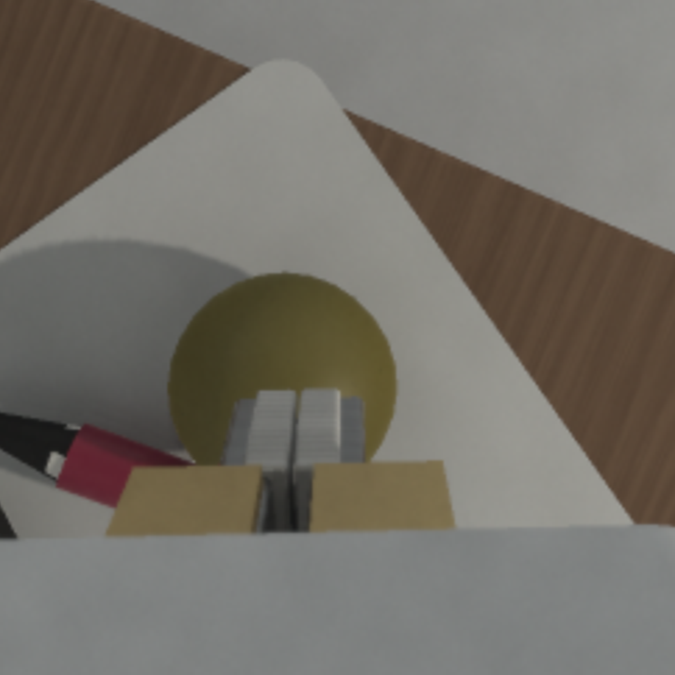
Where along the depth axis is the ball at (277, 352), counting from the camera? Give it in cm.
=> Around 18.7 cm.
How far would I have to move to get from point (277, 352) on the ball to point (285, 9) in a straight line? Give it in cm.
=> Roughly 72.3 cm.
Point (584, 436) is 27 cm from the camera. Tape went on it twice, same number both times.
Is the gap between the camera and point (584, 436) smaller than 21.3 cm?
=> no
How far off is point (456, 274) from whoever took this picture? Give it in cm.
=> It's 25.9 cm away.
